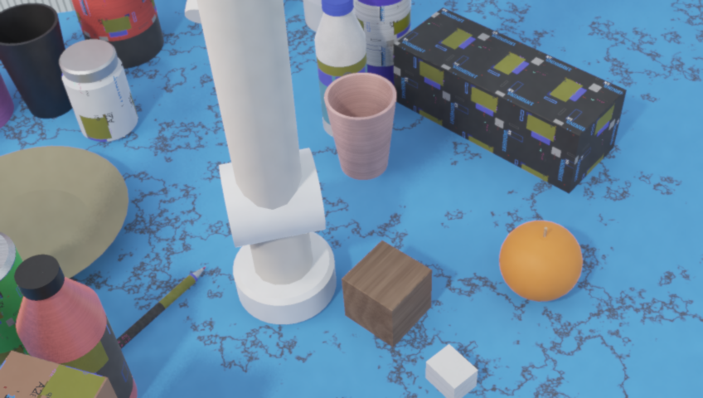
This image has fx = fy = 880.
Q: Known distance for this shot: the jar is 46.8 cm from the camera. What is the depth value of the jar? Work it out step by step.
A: Distance ≈ 46.8 cm (as stated)
So the depth is 46.8 cm.
